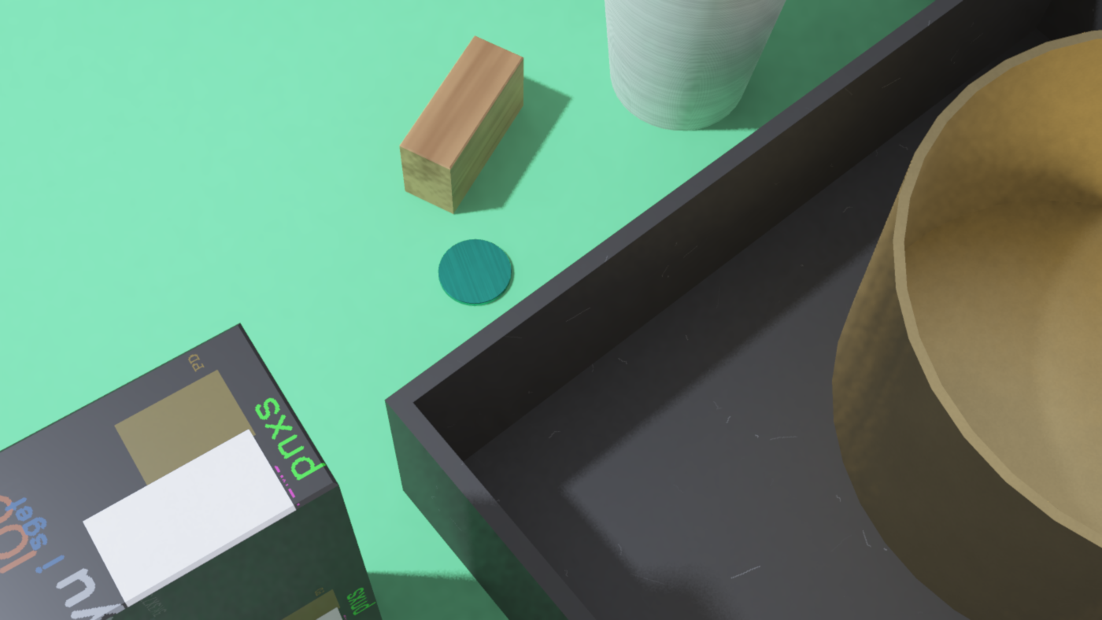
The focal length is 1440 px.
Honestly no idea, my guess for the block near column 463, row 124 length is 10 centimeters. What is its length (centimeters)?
6 centimeters.
